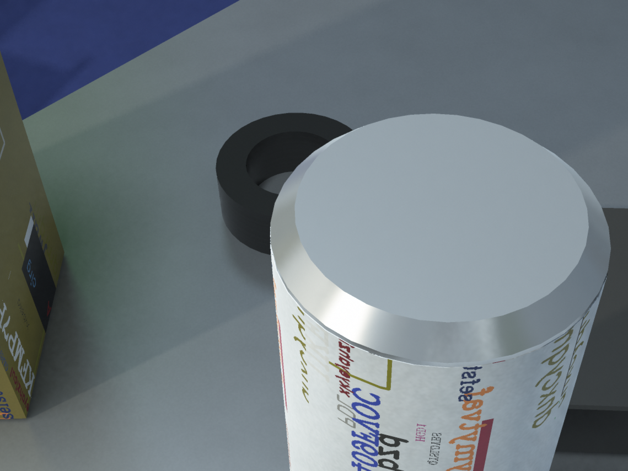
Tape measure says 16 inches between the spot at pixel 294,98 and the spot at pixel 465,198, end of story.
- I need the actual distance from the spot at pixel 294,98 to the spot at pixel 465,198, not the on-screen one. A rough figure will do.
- 16 inches.
